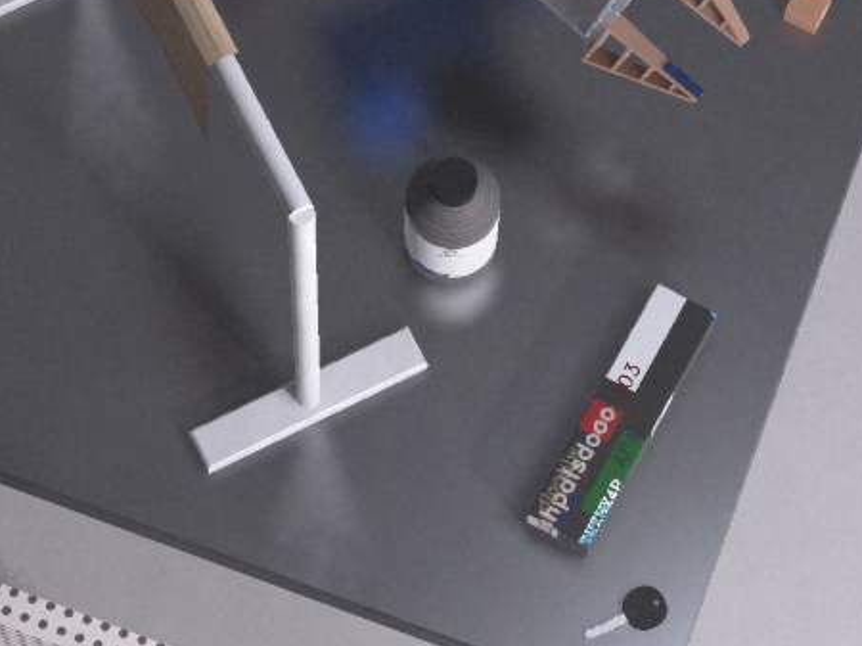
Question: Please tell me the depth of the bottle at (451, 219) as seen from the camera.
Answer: I'd estimate 2.61 meters.

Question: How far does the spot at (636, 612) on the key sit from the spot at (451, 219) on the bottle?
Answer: Looks like 0.28 meters.

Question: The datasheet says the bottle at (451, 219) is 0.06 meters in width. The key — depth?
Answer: 2.65 meters from the camera.

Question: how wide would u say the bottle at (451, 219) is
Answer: From what you told me, 0.06 meters.

